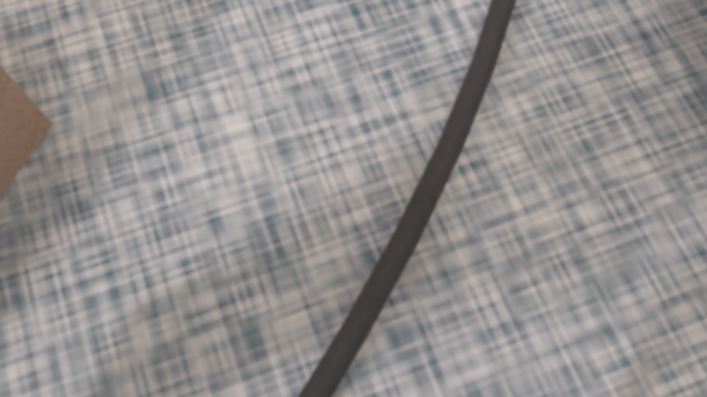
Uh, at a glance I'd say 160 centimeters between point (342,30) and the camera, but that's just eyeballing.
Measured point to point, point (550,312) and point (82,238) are 8 centimeters apart.
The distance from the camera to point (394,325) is 10 centimeters.
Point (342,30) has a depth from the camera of 12 centimeters.
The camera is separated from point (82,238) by 11 centimeters.
